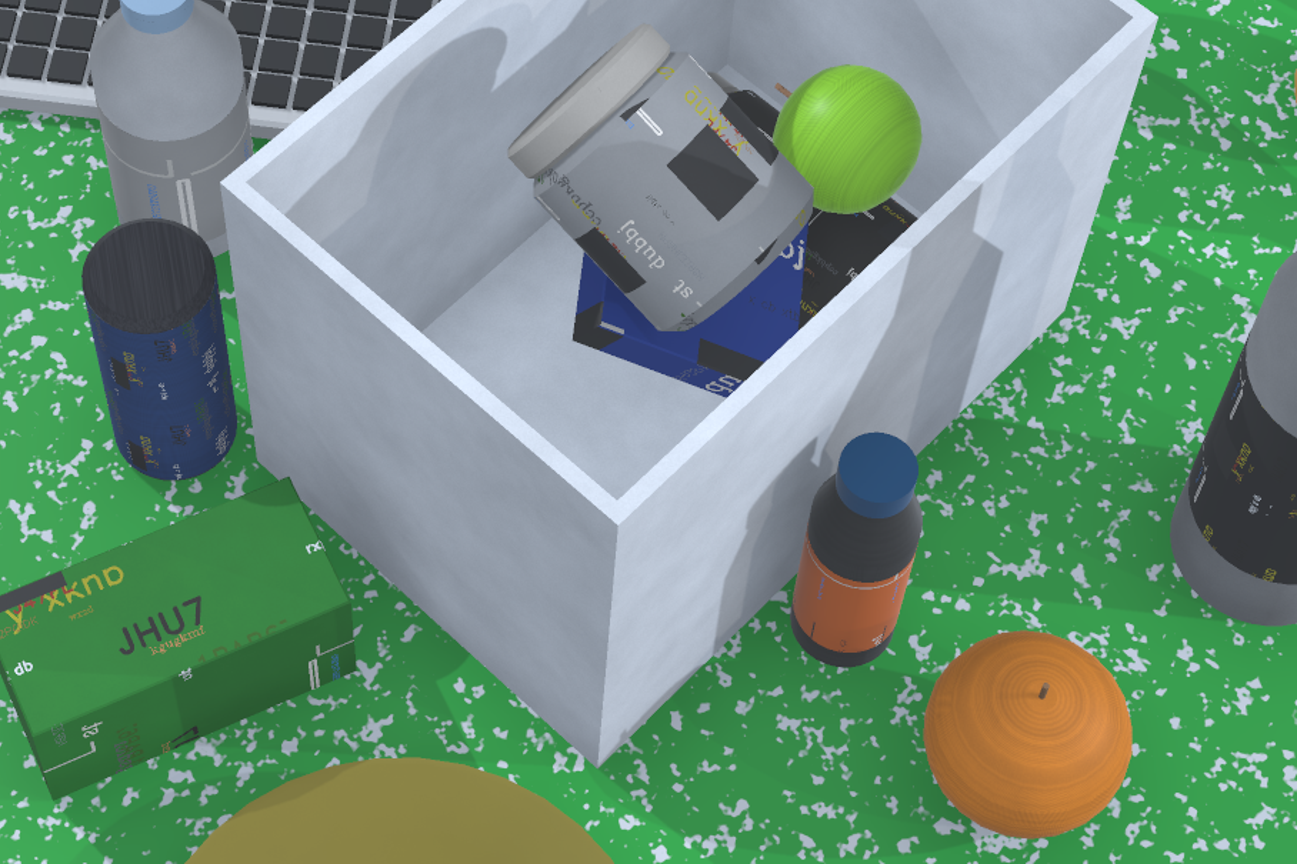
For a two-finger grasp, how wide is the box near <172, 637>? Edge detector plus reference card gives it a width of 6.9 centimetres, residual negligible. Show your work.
Real size = 6.9 cm (given)
Answer: 6.9 cm
